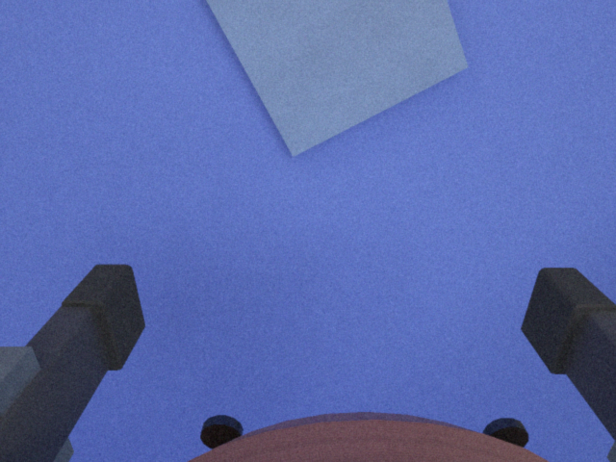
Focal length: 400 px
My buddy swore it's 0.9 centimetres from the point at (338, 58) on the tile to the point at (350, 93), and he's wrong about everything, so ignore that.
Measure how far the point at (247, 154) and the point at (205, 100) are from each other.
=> 3.7 centimetres
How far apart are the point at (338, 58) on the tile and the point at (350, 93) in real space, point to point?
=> 1.8 centimetres
